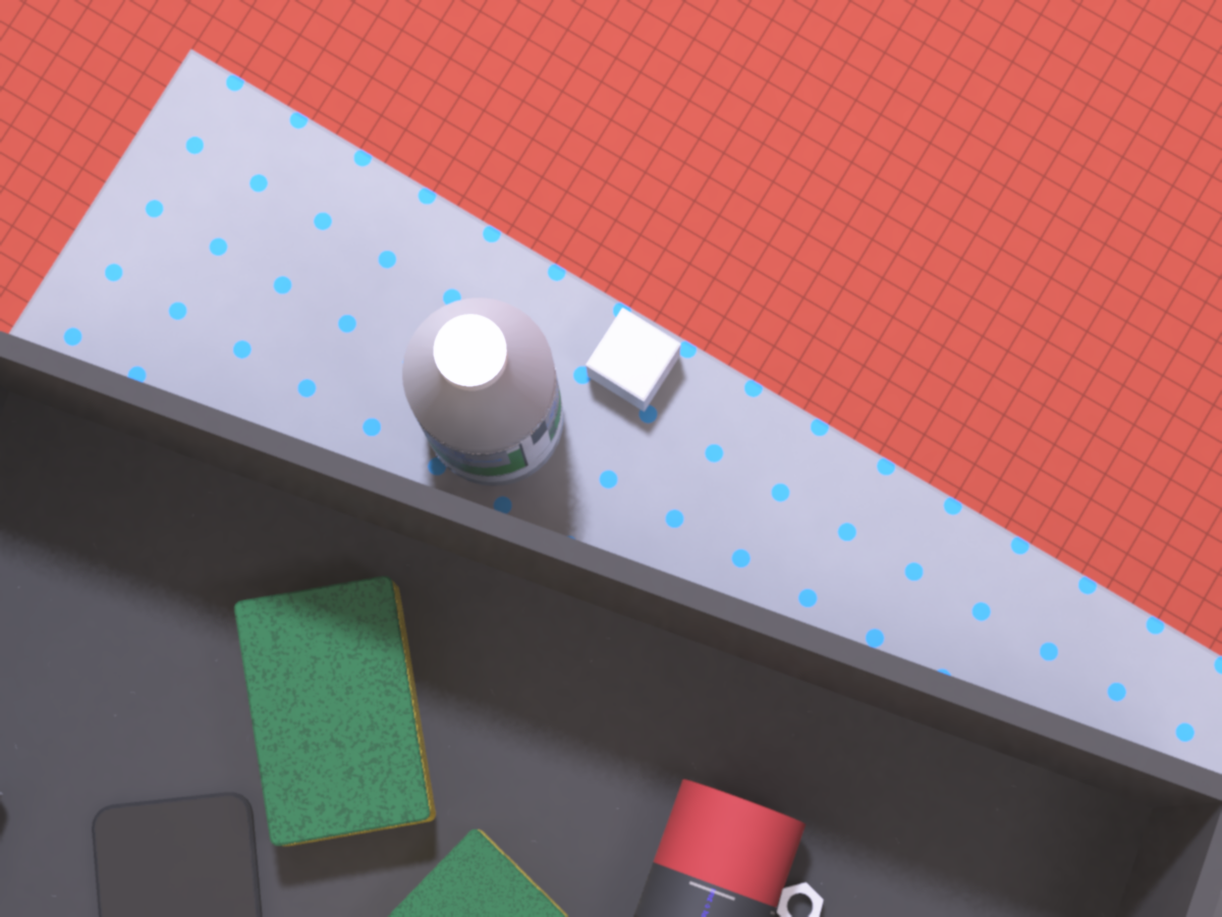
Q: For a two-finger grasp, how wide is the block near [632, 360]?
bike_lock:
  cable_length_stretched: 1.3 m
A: 0.035 m
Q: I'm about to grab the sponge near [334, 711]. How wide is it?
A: 0.076 m
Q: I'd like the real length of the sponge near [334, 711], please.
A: 0.114 m
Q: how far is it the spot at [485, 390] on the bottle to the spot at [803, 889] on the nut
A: 0.293 m
